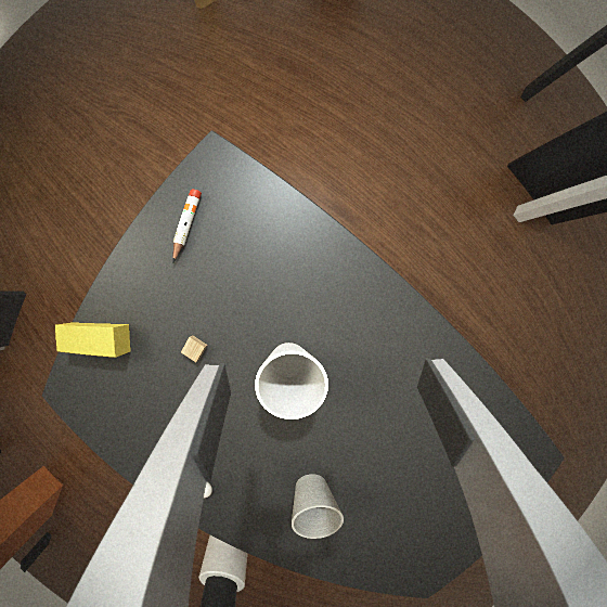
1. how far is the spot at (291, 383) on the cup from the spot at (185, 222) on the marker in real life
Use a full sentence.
The Euclidean distance from the spot at (185, 222) on the marker to the spot at (291, 383) on the cup measures 235 mm.
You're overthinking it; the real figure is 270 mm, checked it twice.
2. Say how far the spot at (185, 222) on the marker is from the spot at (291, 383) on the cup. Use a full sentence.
Measured point to point, the spot at (185, 222) on the marker and the spot at (291, 383) on the cup are 270 mm apart.
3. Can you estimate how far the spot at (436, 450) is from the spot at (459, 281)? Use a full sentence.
Going straight from the spot at (459, 281) to the spot at (436, 450) covers 1173 mm.
